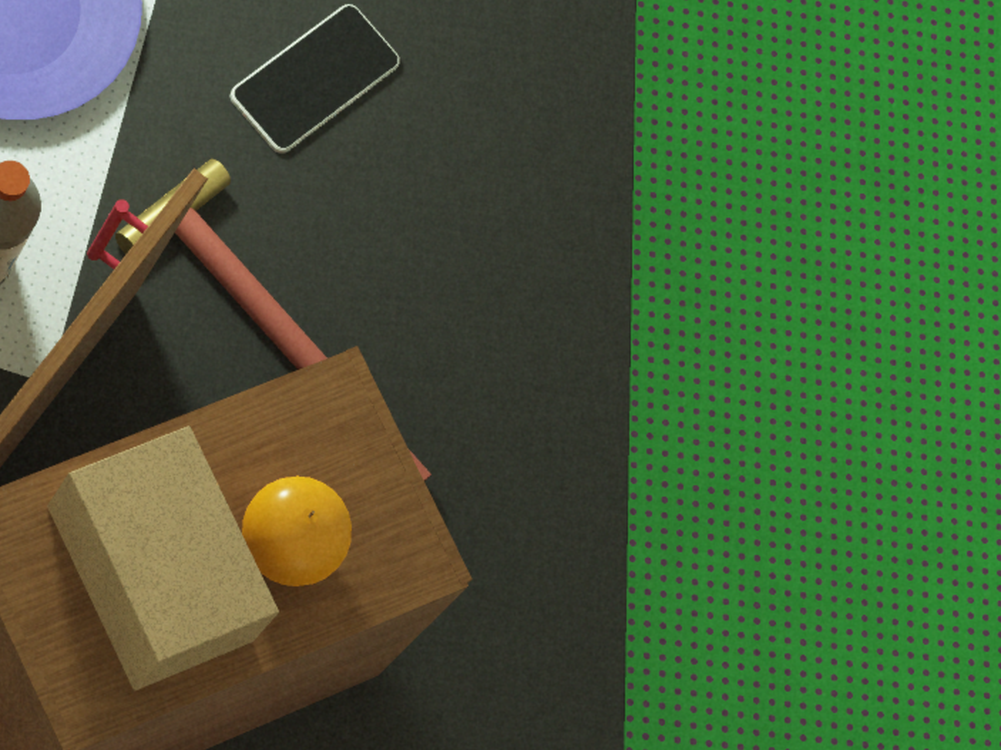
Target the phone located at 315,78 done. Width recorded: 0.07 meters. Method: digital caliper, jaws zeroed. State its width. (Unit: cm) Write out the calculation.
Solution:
True size ≈ 7.0 cm (as stated)
There's nothing to calculate: the width is 7.0 cm.
